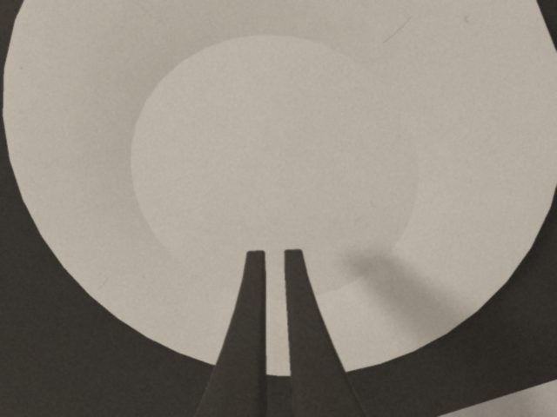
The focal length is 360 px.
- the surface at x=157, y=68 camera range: 5.2 inches
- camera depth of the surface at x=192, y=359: 8.7 inches
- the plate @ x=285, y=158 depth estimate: 5.8 inches
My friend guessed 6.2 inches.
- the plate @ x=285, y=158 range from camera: 5.8 inches
